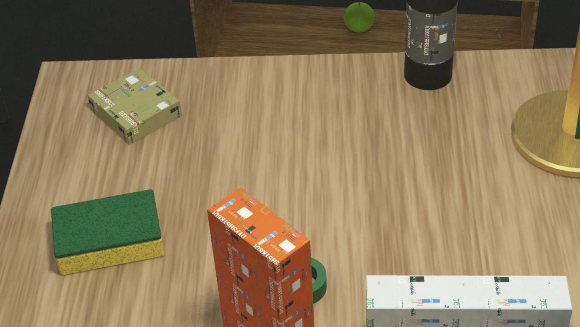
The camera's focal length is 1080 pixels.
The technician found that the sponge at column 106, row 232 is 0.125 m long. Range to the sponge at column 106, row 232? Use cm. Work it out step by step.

True span = 12.5 cm, as given
Edge pixels: (53, 241), (158, 222)
Span in pixels = √((158 - 53)² + (241 - 222)²) = 107 px
Depth = focal length · true span / span in pixels = 1080 · 12.5 / 107 = 126.2 cm
